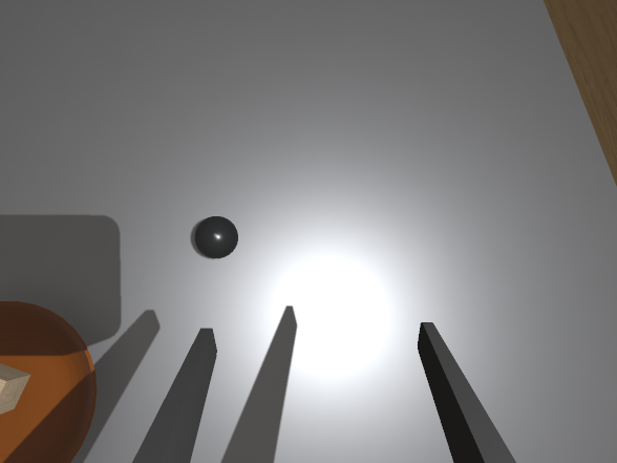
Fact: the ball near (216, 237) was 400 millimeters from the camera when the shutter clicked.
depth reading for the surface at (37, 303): 416 millimeters.
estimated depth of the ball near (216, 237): 400 millimeters.
